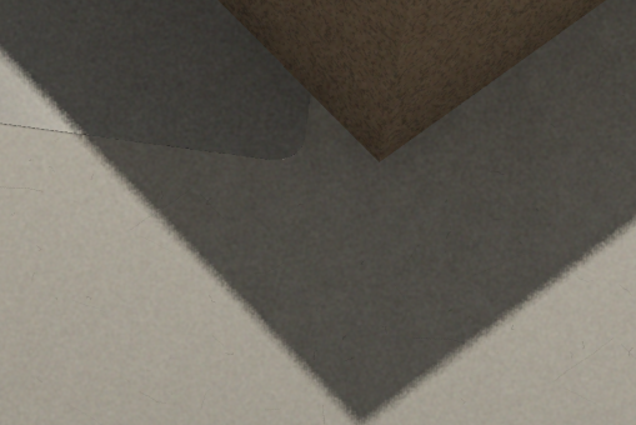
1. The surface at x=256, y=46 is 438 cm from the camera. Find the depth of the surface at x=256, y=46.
438 cm
